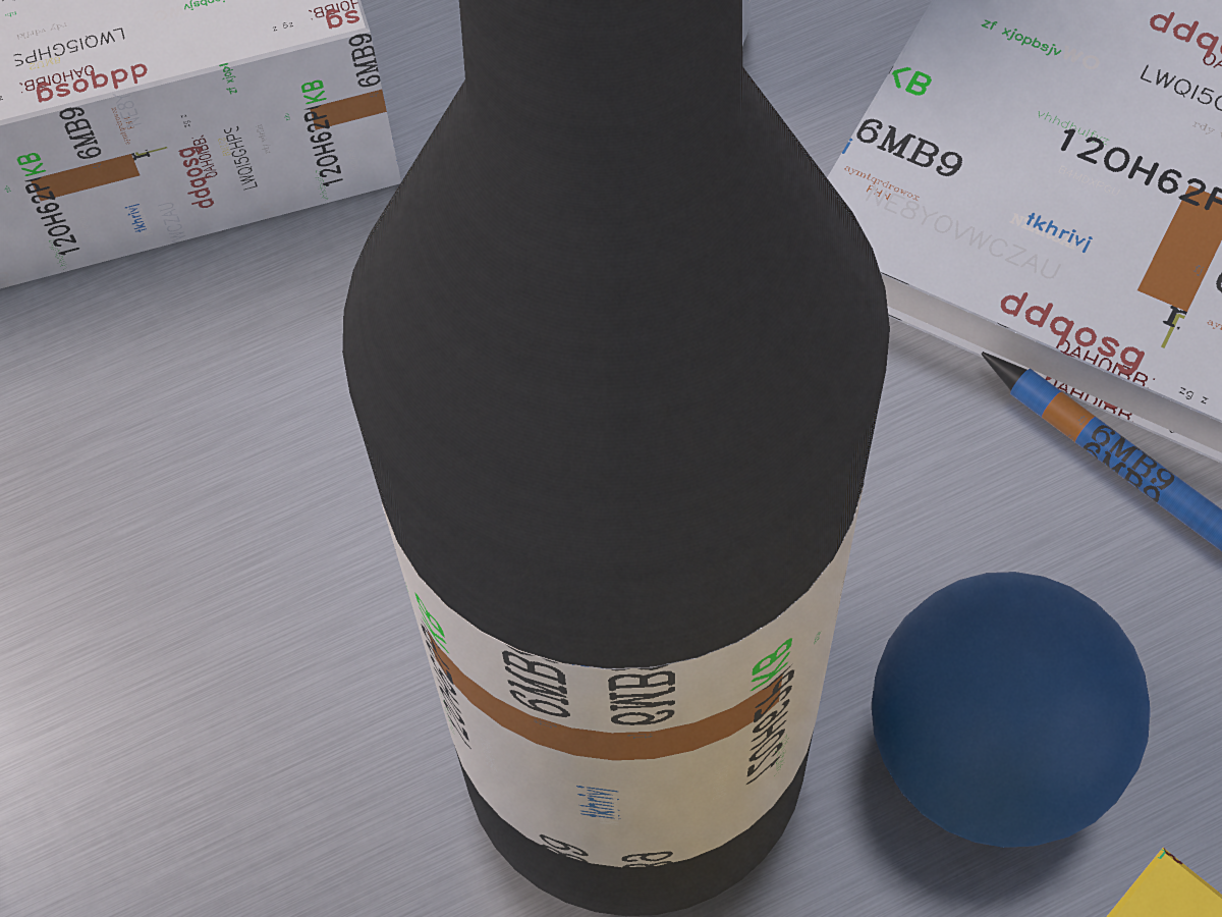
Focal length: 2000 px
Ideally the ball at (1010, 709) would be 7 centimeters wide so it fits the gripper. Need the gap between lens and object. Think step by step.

Physical size: about 5.5 cm
Endpoints: (894, 632), (1126, 787)
Size in the image = sqrt((1126 - 894)^2 + (787 - 632)^2) = 279 px
Depth = focal length * physical size / size in the image = 2000 * 5.5 / 279 = 39.4 cm
